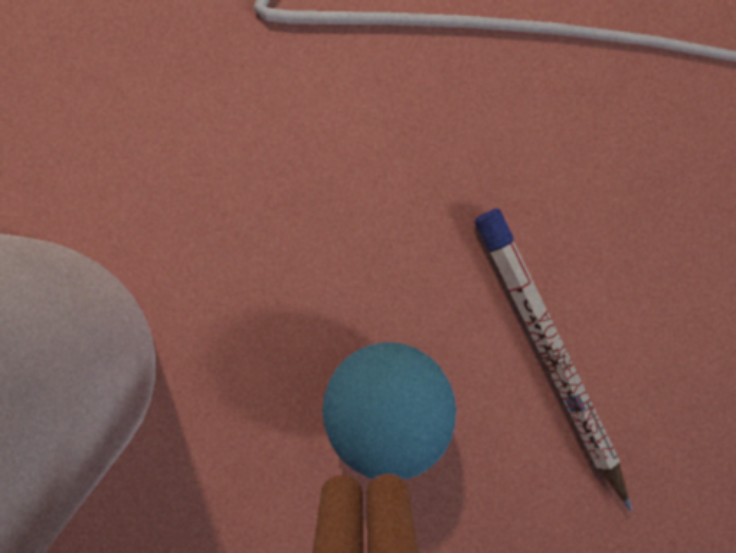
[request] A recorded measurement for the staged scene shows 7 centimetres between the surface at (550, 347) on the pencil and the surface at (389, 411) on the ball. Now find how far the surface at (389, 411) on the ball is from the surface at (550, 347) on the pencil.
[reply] 7 centimetres.
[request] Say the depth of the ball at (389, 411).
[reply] Roughly 10.8 centimetres.
